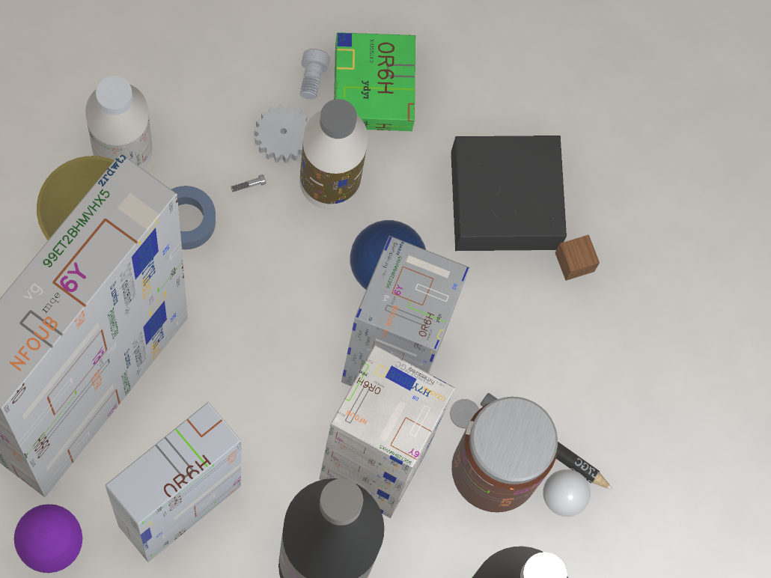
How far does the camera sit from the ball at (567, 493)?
1.65 m
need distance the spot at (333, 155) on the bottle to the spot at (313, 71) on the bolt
0.16 m
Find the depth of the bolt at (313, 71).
1.78 m
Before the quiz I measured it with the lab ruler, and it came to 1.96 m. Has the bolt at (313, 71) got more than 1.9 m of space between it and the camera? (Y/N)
Y
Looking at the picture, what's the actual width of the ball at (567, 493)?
0.04 m
